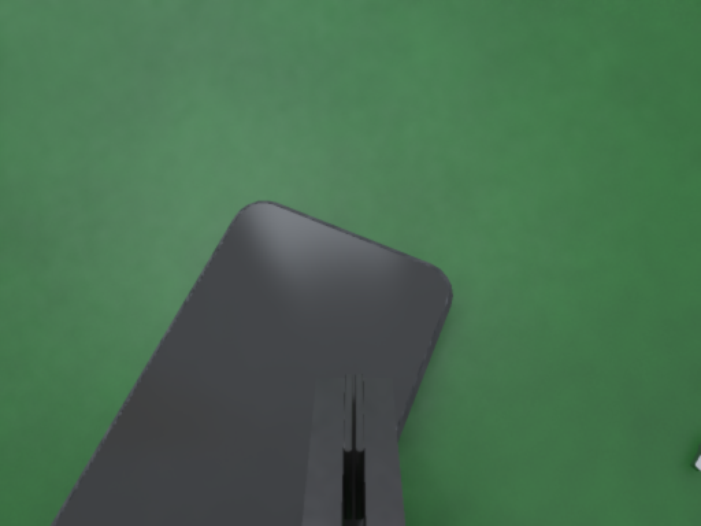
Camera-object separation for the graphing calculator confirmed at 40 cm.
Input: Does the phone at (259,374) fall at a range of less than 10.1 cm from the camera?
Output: Nope.
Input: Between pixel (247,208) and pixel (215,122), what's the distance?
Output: 4.6 cm.
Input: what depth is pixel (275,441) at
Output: 13.5 cm.
